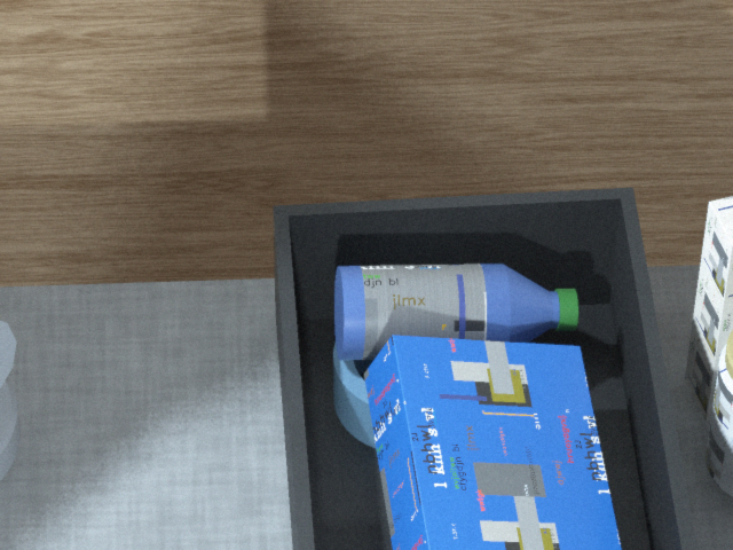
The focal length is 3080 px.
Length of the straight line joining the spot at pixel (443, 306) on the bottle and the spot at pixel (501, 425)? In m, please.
0.11 m
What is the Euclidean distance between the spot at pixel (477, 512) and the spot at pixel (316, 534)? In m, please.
0.16 m
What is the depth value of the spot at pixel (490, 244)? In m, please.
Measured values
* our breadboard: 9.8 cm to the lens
2.24 m
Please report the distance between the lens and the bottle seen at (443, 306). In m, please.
2.15 m
